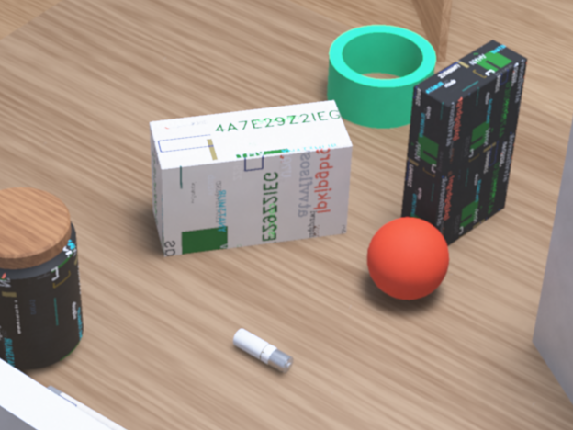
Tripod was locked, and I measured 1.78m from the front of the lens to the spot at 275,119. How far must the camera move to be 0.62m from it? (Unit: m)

1.16

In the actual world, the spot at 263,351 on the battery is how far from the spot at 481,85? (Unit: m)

0.36

